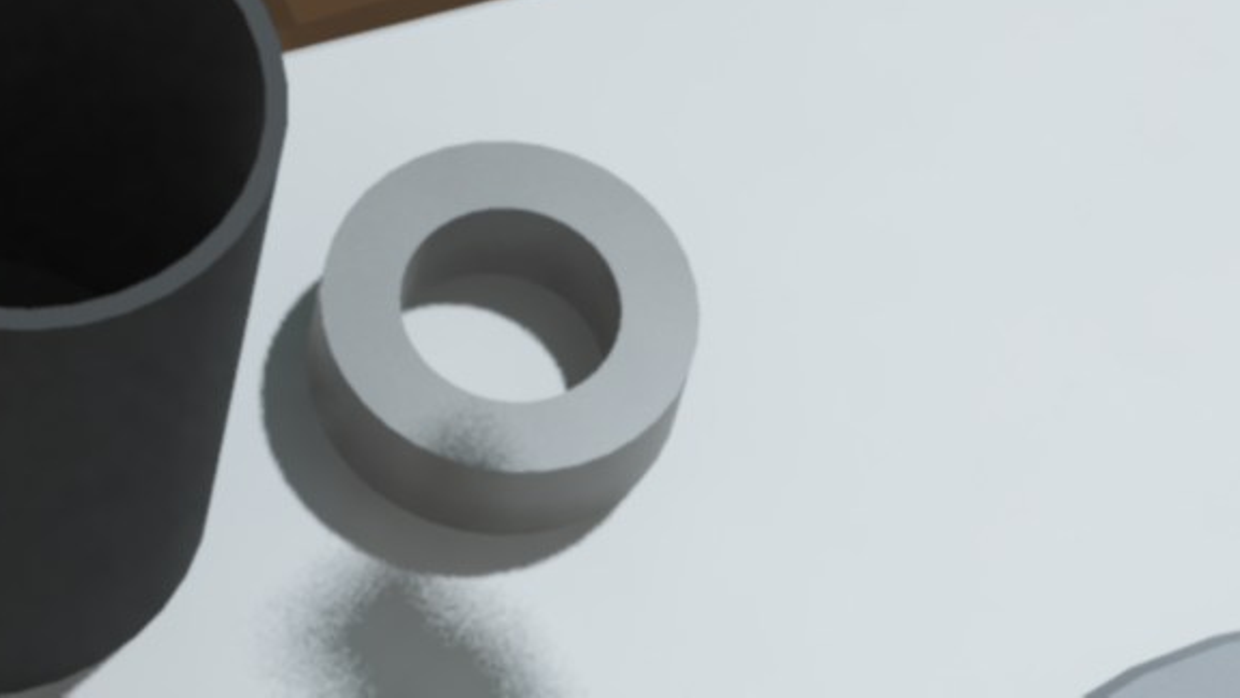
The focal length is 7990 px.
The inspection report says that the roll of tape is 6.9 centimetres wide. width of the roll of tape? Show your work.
True size = 6.9 cm (given)
So the width is 6.9 cm.
